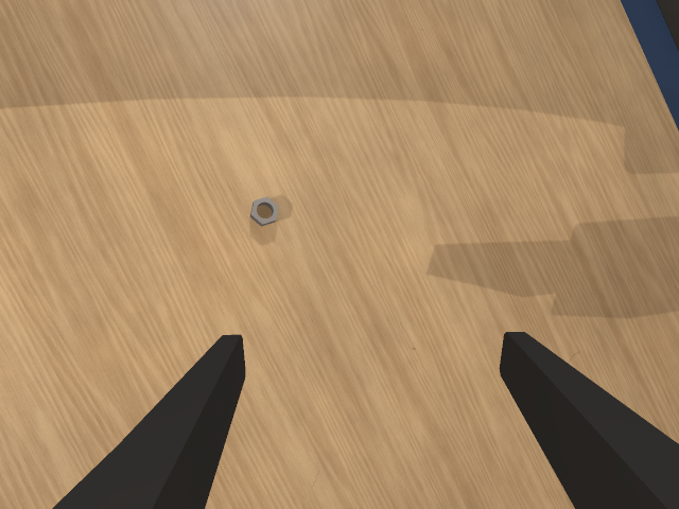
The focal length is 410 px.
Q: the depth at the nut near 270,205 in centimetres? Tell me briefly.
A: I'd estimate 21.3cm.
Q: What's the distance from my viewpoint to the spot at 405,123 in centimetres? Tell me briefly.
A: Roughly 24.7cm from the viewpoint.
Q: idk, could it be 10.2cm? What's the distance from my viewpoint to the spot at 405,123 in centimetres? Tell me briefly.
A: It's 24.7cm away.
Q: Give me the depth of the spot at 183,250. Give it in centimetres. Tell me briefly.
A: 20.3cm.
